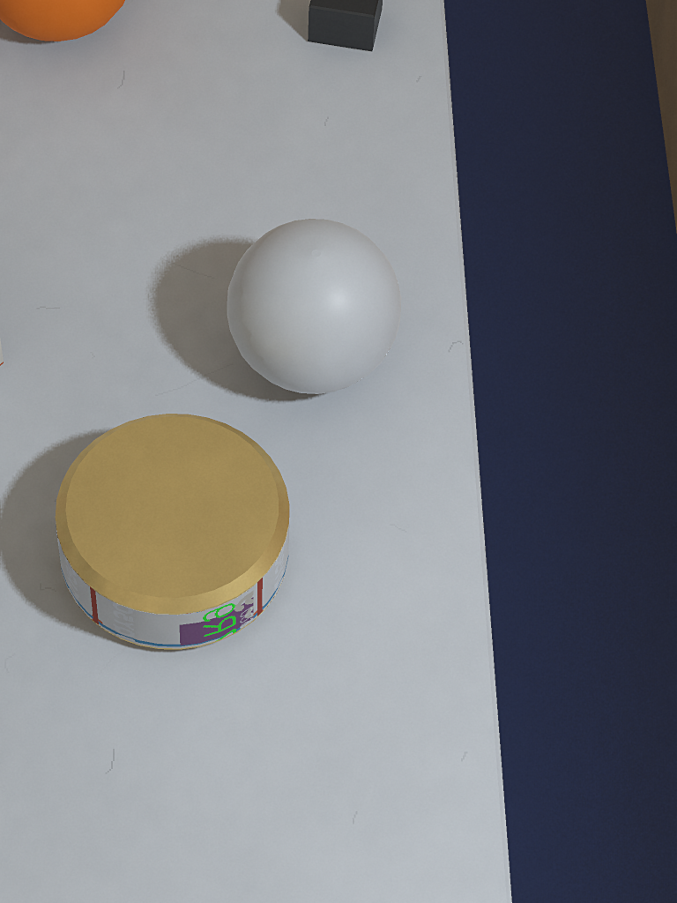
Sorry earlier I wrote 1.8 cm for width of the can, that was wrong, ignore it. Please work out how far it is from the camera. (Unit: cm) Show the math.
Physical span ≈ 8.3 cm
Edges: (56, 531), (288, 531)
Apparent span = 288 − 56 = 232 px
Focal length ≈ 2550 px
Distance = focal length × physical span / apparent span = 2550 × 8.3 / 232 = 91.2 cm
